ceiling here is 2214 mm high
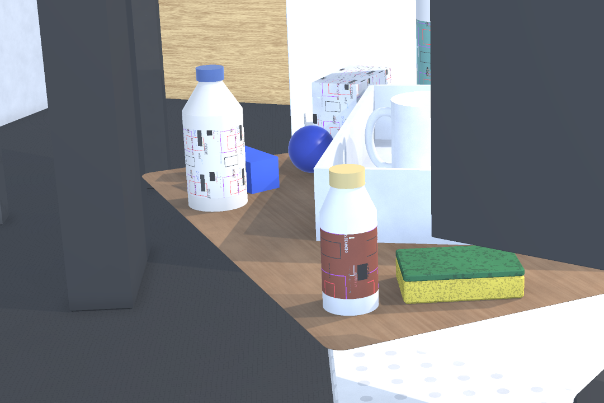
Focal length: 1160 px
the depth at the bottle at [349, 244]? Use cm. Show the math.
Physical span ≈ 12.7 cm
Edge pixels: (346, 164), (351, 315)
Span in pixels = √((351 − 346)² + (315 − 164)²) = 151 px
Depth = focal length × physical span / span in pixels = 1160 × 12.7 / 151 = 97.6 cm
